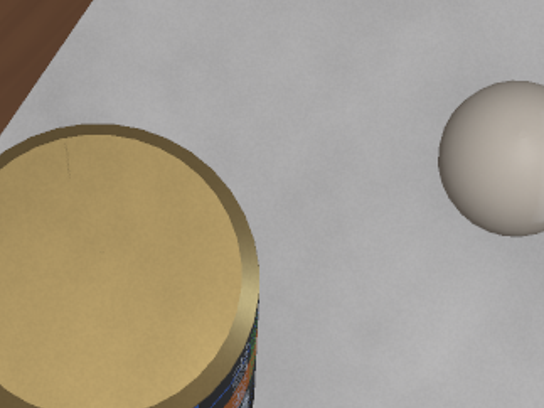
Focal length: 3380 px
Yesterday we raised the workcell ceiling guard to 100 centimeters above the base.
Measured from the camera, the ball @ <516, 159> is 84.3 centimeters away.
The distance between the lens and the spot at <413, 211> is 87.9 centimeters.
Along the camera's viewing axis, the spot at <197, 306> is 75.7 centimeters out.
